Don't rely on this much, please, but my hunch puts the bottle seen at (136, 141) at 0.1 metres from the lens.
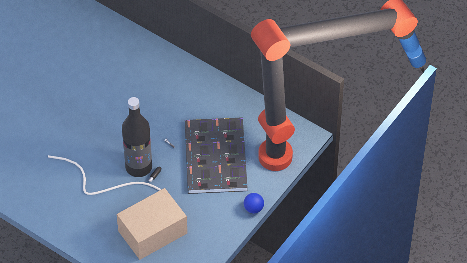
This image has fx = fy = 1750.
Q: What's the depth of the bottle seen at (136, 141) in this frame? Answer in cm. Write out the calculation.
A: True span ~ 7.5 cm
Endpoints: (122, 138), (150, 136)
Span in the image = sqrt((150 - 122)**2 + (138 - 136)**2) = 28 px
Depth = focal length * true span / span in the image = 1750 * 7.5 / 28 = 468.8 cm
